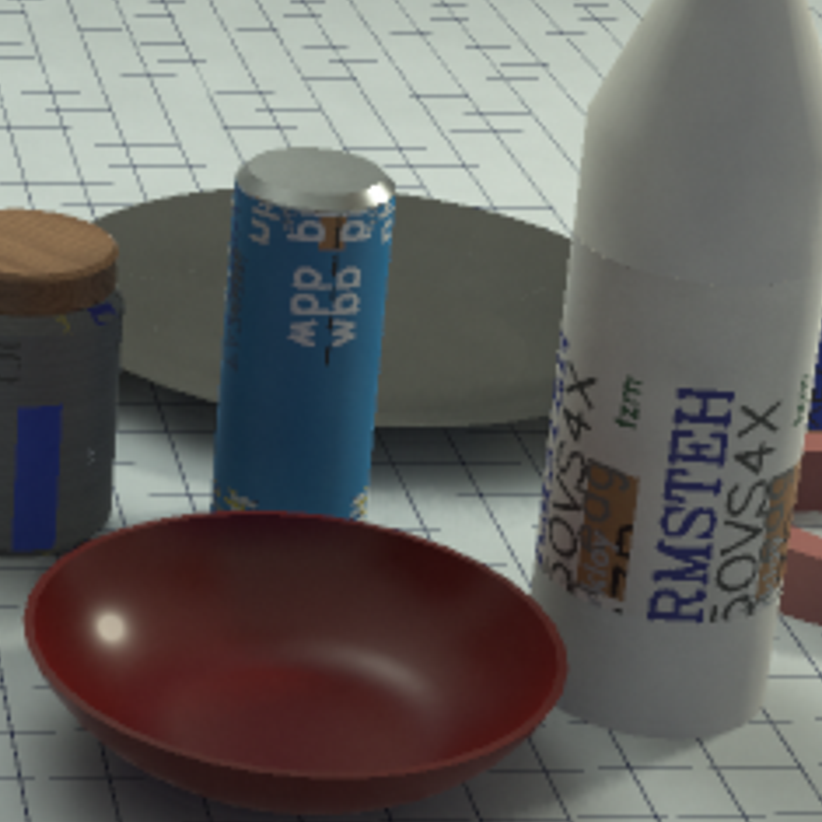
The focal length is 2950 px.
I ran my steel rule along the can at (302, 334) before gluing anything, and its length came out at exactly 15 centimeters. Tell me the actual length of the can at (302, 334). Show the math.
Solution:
True size ≈ 15.0 cm (given)
Answer: 15.0 cm
